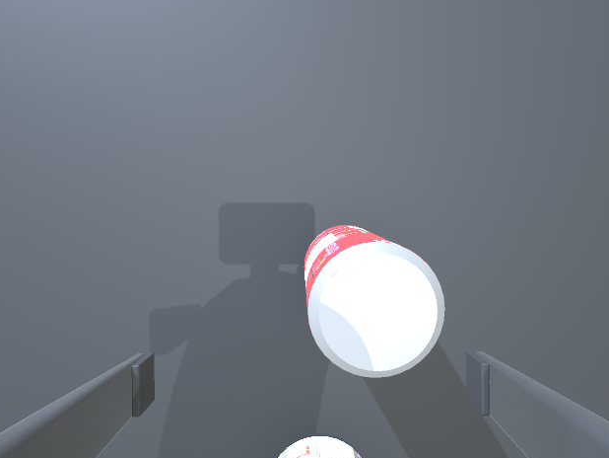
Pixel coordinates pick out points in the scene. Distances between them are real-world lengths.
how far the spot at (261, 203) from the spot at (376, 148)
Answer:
Somewhere around 8.3cm.
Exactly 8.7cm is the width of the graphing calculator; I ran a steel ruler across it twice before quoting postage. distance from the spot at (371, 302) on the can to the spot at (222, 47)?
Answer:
Looks like 20.5cm.
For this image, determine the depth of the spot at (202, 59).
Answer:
30.7cm, roughly.
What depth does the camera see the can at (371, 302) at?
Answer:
The can at (371, 302) sits about 18.1cm away.
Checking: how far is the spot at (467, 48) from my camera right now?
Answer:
I'd say 30.8cm.
